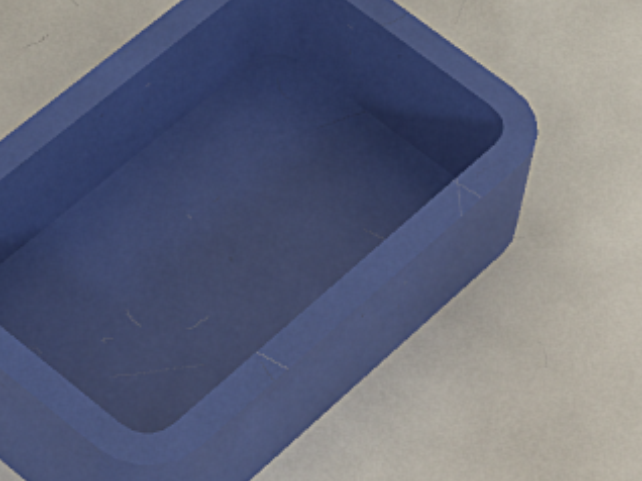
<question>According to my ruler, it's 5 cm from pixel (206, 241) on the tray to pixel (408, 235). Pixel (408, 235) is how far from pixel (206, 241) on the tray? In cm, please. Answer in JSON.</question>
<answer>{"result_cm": 5}</answer>
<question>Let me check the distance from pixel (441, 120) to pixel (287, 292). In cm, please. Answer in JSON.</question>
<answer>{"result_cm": 5}</answer>
